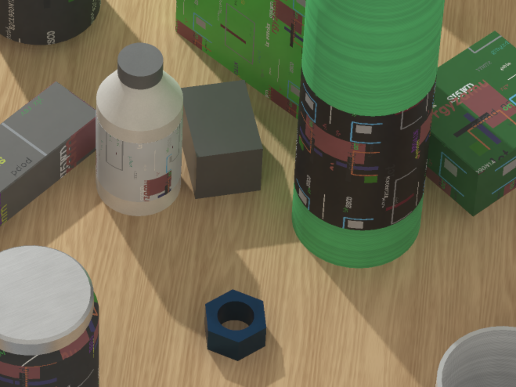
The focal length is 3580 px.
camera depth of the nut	237cm.
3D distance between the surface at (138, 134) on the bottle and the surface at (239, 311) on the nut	13cm.
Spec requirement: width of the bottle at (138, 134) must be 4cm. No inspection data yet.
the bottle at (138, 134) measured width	6cm.
